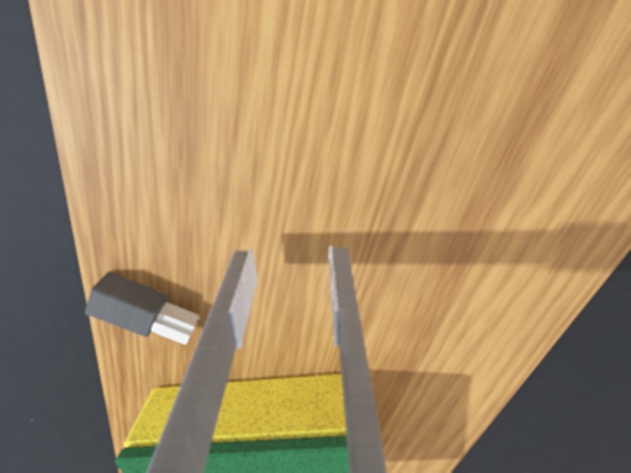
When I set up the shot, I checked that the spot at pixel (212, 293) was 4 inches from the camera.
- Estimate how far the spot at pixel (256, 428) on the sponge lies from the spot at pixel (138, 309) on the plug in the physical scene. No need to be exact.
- 2 inches.
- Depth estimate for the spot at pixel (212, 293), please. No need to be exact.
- 4 inches.
